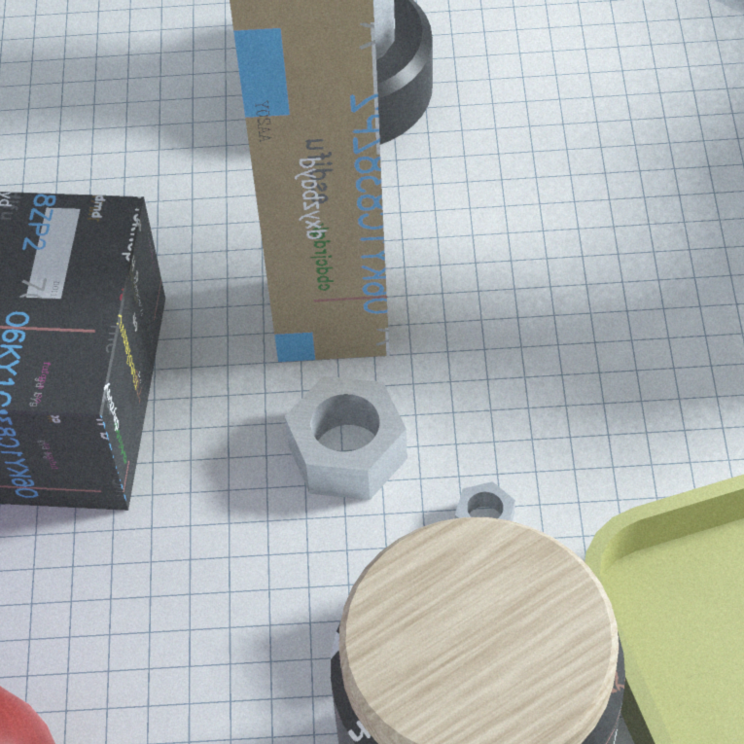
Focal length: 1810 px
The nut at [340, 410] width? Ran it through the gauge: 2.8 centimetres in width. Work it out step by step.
Actual size ≈ 2.8 cm, as given
There's nothing to calculate: the width is 2.8 cm.
